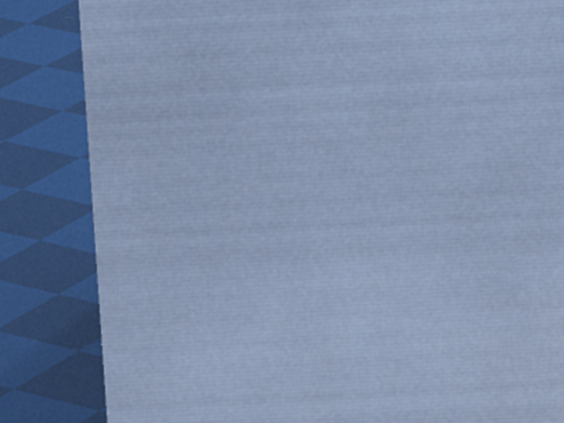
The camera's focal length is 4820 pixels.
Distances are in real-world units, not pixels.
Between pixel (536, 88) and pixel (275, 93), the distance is 38 mm.
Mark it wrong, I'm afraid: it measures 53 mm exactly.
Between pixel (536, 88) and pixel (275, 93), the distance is 53 mm.
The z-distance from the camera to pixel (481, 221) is 987 mm.
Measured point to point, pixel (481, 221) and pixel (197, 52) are 69 mm apart.
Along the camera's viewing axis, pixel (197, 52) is 972 mm out.
